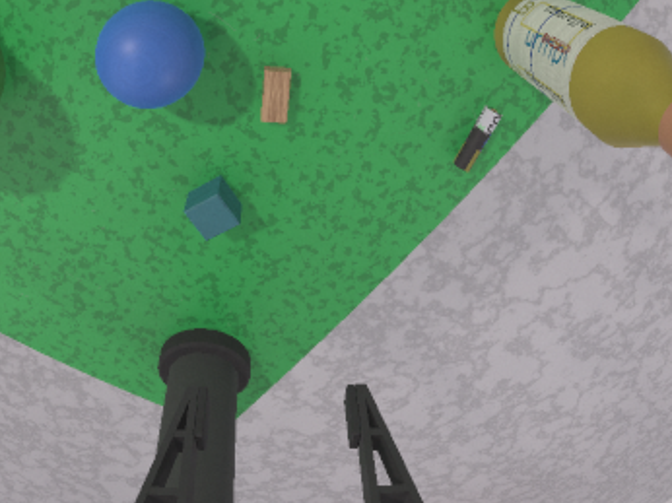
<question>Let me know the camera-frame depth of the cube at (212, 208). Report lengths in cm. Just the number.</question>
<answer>35.2</answer>
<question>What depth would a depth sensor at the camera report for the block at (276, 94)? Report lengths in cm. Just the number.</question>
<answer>32.7</answer>
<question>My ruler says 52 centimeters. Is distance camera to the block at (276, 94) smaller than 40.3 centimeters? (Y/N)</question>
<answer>N</answer>
